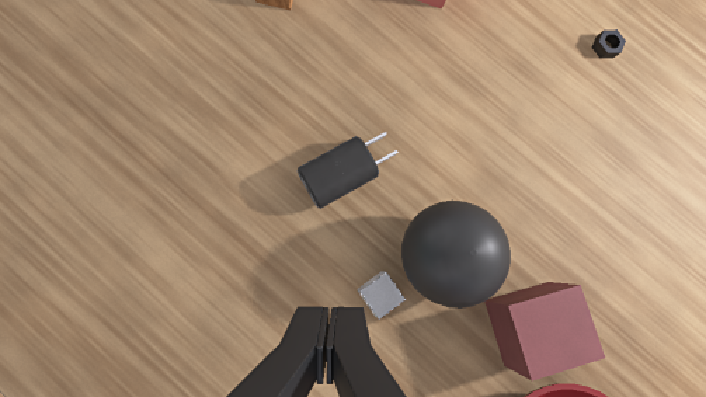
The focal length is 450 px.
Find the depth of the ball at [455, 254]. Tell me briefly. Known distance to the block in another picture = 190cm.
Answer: Approximately 21.5cm.
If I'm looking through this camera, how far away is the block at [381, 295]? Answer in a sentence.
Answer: It's about 24.6cm away.
